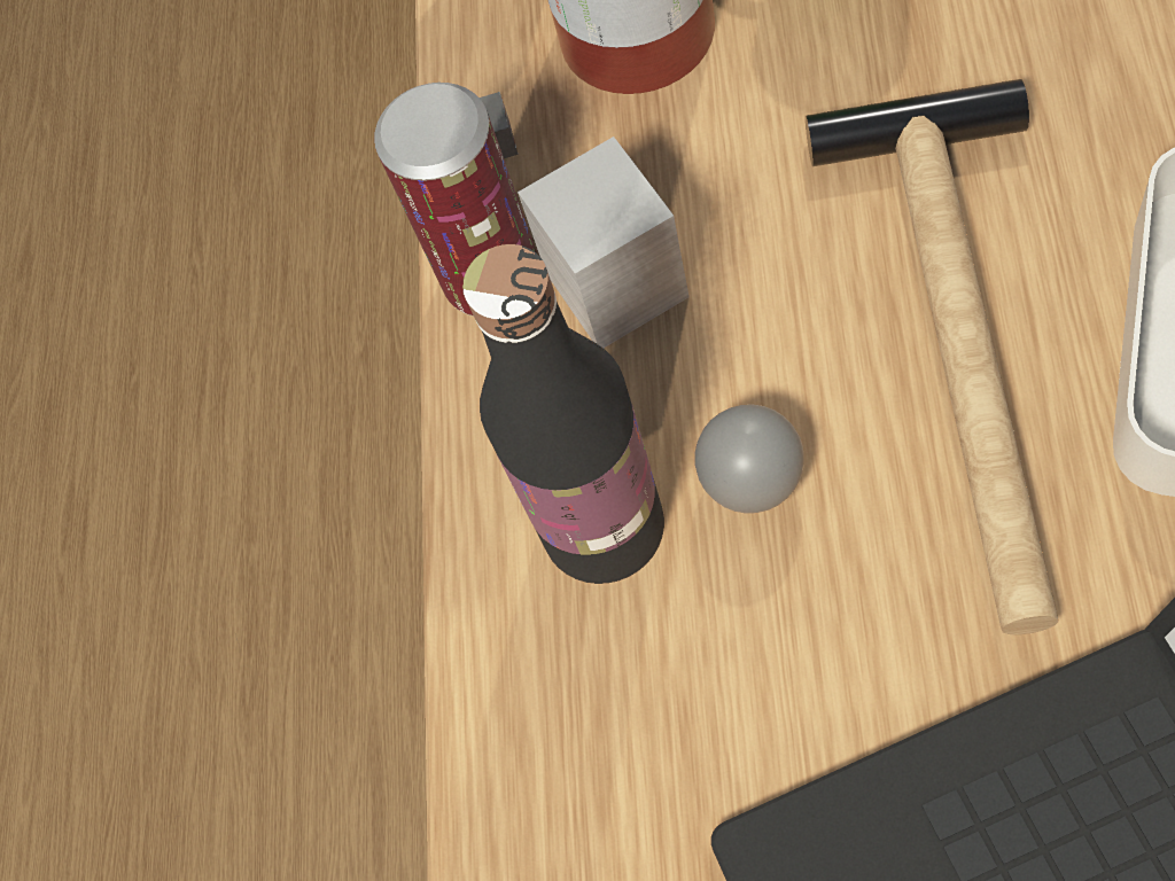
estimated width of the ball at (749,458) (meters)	0.05
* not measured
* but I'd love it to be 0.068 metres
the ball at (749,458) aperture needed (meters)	0.05
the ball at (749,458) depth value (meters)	0.687
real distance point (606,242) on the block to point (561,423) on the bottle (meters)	0.156
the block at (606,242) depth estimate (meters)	0.714
